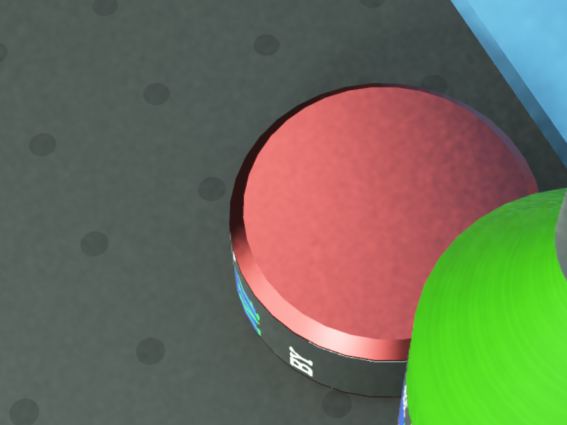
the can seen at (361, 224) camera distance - 14.5 inches
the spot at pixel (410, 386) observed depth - 10.2 inches
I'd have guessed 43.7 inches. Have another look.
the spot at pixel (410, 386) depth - 10.2 inches
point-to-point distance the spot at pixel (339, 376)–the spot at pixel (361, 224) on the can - 1.6 inches
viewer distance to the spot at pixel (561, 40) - 16.7 inches
